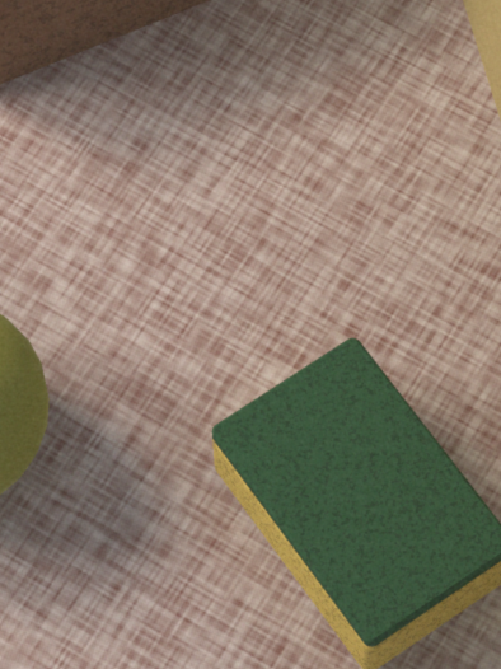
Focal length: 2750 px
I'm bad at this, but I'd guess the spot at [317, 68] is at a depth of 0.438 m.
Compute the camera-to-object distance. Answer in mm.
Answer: About 943 millimetres
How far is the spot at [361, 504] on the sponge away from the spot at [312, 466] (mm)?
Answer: About 20 millimetres
